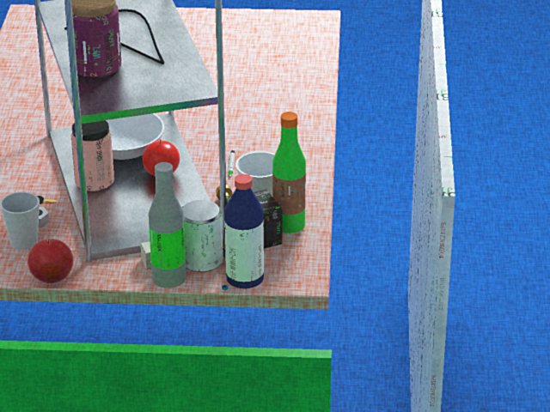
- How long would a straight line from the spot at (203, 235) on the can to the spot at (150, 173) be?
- approx 0.31 meters
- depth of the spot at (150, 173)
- Estimated at 3.15 meters.
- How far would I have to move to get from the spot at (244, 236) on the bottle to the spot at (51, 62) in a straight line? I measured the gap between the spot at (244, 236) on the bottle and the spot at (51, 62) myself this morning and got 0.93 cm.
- It looks closer to 0.93 meters, so I'd double-check that 0.93 cm.
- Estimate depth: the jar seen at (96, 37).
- 2.86 meters, roughly.
